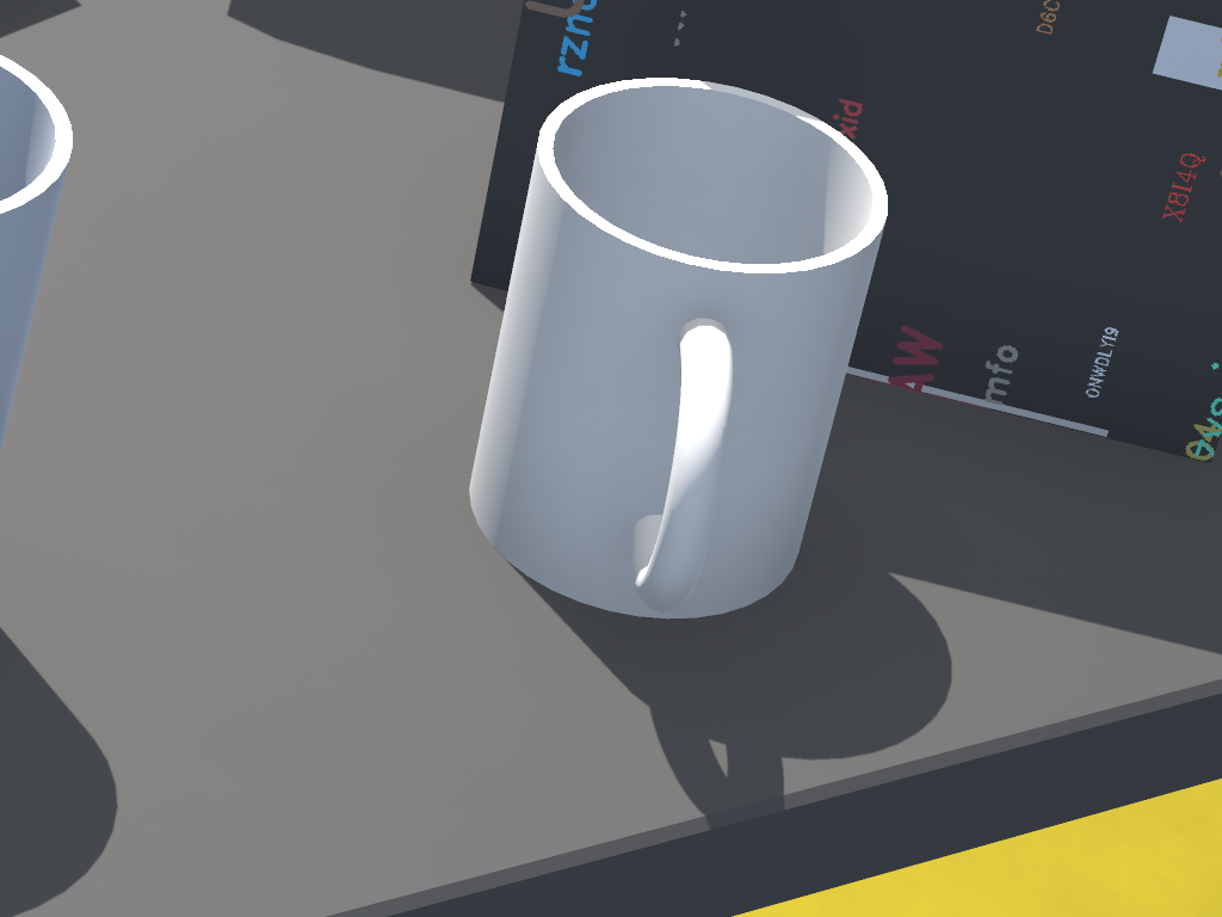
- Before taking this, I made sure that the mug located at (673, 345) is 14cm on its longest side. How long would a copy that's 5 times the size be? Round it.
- It works out to 70cm.
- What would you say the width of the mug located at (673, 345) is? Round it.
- 9cm wide.
